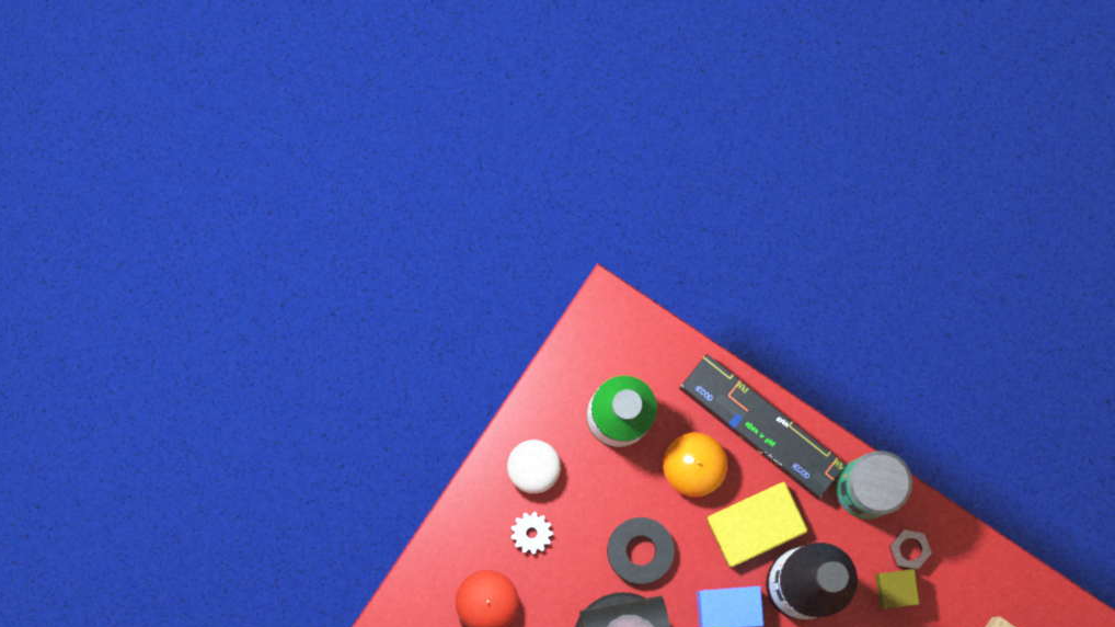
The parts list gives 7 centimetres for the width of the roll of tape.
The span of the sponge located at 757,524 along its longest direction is 9 centimetres.
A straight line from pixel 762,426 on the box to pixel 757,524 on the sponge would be 10 centimetres long.
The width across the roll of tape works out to 7 centimetres.
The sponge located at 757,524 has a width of 6 centimetres.
